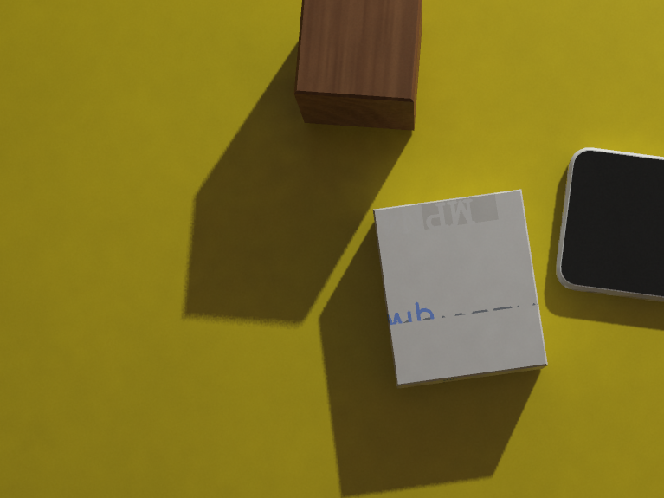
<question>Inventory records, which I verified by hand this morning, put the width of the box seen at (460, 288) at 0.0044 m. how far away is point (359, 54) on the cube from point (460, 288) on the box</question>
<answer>about 0.117 m</answer>
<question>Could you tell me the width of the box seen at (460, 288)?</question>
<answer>0.0044 m can't be right. It looks like about 0.071 m.</answer>
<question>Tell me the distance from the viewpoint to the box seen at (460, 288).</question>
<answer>about 0.586 m</answer>
